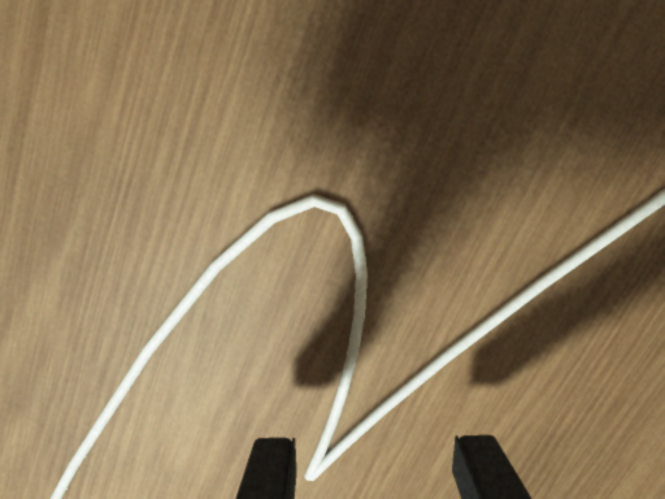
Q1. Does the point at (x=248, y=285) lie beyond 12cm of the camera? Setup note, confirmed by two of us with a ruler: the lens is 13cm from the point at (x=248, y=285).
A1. yes

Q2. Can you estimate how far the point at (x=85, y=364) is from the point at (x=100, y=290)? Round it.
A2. 3cm

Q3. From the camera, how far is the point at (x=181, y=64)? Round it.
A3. 11cm

